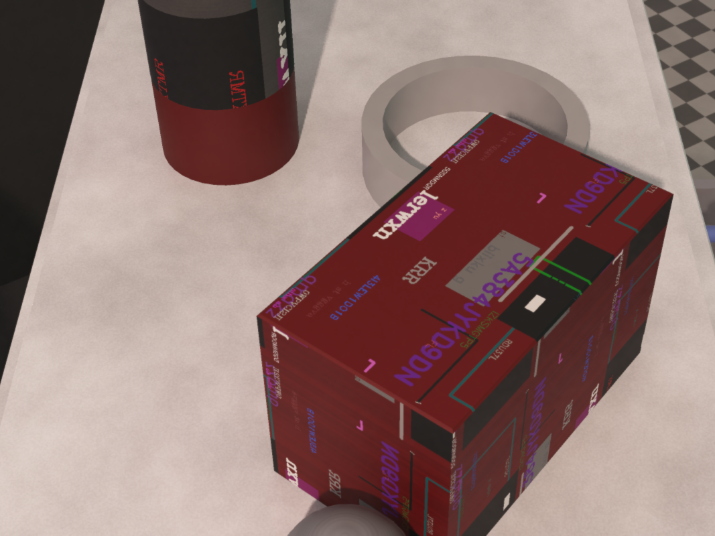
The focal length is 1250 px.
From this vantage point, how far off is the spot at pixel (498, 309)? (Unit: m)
0.365 m.
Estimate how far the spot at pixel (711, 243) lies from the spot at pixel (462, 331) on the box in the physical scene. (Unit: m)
0.429 m.
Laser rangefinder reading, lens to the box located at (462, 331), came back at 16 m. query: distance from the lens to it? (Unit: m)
About 0.36 m, going by the photo. Is 16 m a typo?
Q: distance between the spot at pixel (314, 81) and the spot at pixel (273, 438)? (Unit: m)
0.222 m.
